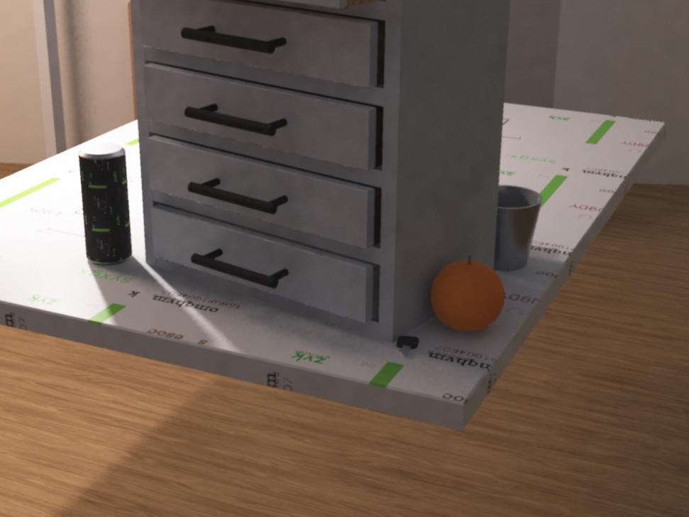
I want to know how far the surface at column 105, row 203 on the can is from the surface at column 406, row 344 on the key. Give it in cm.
It's about 39.4 cm.
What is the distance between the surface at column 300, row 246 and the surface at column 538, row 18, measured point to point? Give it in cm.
I get 245.7 cm.
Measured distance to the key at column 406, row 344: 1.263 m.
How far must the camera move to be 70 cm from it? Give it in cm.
It works out to 56.3 cm.
